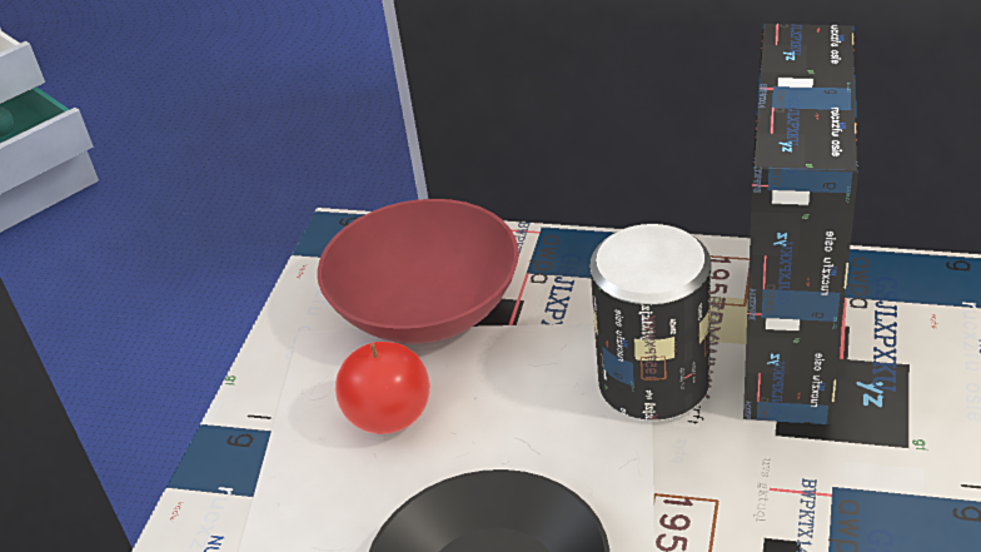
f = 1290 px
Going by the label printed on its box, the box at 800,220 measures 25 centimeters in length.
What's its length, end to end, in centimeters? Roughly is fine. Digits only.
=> 25
